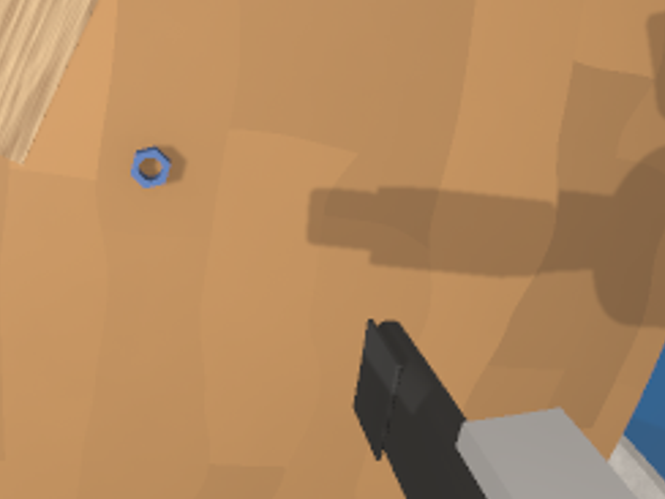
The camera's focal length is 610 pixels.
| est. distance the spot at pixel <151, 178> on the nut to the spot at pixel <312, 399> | 12.2cm |
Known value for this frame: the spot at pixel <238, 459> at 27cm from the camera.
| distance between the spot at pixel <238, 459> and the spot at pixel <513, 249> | 15.5cm |
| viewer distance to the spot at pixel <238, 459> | 27cm |
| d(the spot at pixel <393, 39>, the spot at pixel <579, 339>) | 17.8cm |
